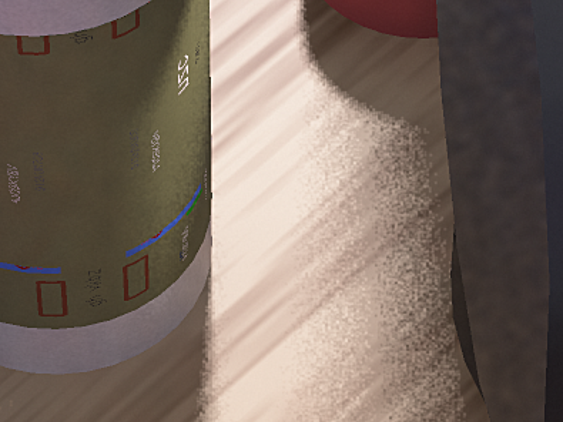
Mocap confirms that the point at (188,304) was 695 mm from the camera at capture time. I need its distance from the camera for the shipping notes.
The range from the camera to the point at (188,304) is 695 mm.
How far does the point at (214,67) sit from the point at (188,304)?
Between the point at (188,304) and the point at (214,67), the distance is 58 mm.
